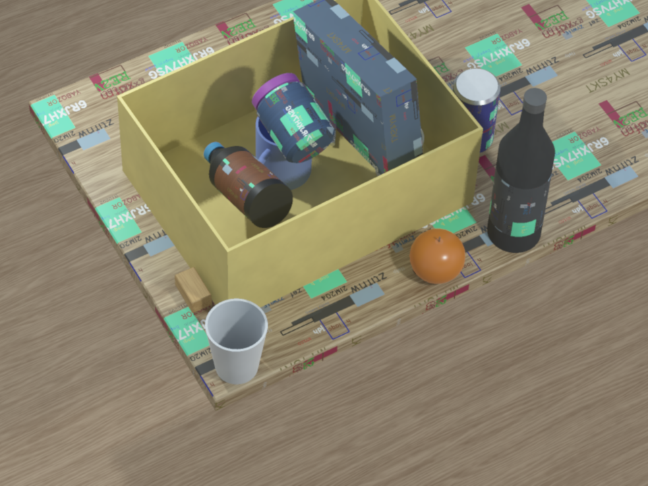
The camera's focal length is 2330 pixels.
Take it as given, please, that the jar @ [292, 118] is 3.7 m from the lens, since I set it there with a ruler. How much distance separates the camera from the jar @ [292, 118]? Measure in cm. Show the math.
Distance ~ 370.0 cm (from the question)
There's nothing to calculate: the depth is 370.0 cm.
